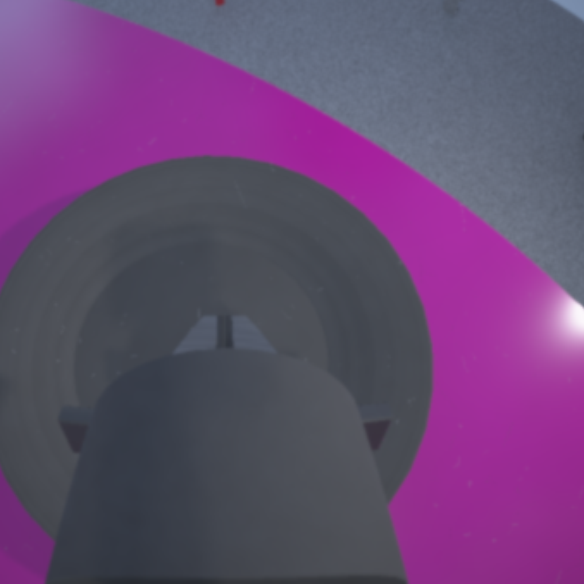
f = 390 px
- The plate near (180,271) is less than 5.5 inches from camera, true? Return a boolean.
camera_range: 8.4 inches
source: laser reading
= false
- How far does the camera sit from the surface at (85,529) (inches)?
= 1.8
